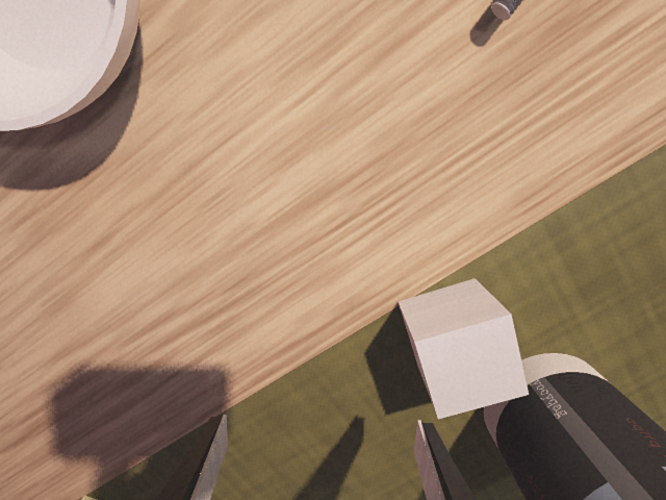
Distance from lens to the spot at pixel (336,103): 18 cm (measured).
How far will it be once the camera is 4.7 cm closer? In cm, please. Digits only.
13.3

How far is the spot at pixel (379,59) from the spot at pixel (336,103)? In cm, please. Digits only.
2.7

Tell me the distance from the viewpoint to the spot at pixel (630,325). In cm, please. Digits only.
21.3

